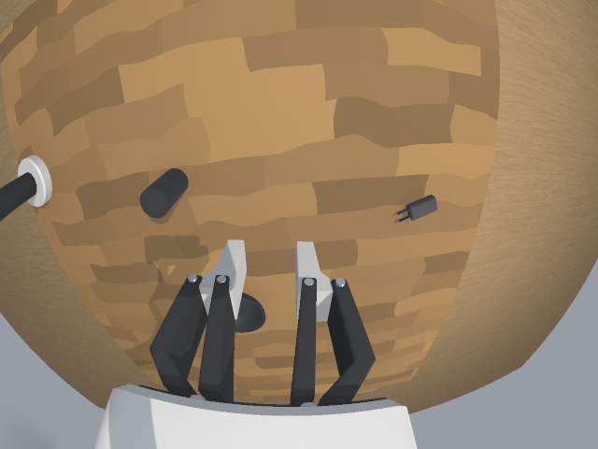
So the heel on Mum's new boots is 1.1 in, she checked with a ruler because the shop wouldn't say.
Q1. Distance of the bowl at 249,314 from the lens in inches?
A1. 16.5

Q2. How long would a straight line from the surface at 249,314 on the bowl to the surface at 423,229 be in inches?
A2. 12.7

